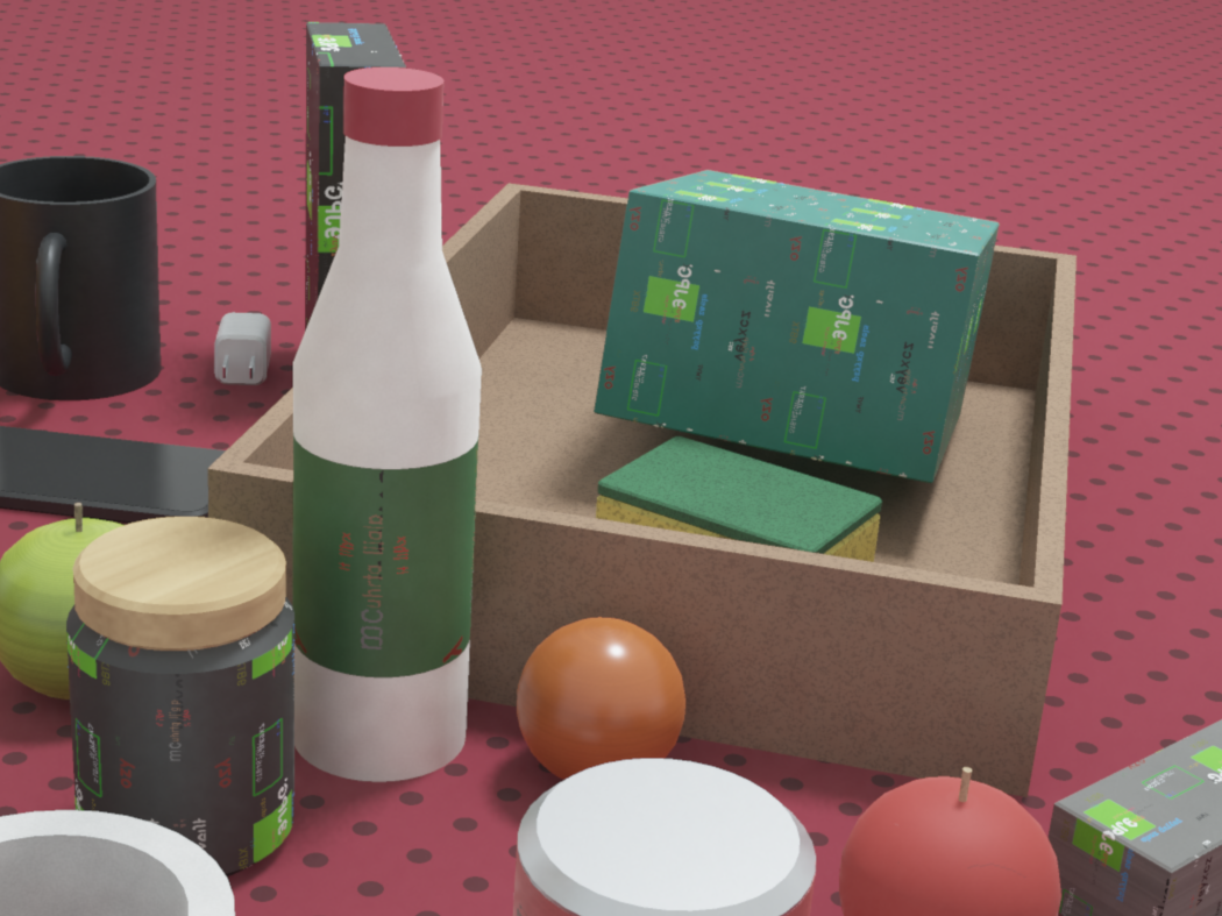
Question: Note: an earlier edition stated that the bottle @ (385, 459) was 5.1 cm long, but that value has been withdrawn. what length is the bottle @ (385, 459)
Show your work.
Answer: Depth ≈ 63.4 cm
Edge pixels: (386, 68), (386, 780)
Size in the image = 780 − 68 = 712 px
Focal length ≈ 1990 px
True size = depth × size in the image ÷ focal length = 63.4 × 712 ÷ 1990 = 22.7 cm
